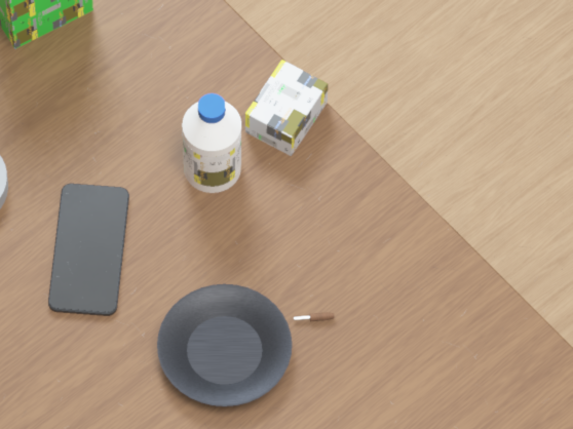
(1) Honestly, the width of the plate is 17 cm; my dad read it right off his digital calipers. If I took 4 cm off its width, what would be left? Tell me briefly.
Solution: That comes to 13 cm.
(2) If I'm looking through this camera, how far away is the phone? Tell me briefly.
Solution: 450 cm from the camera.
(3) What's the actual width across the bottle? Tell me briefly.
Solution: 7 cm
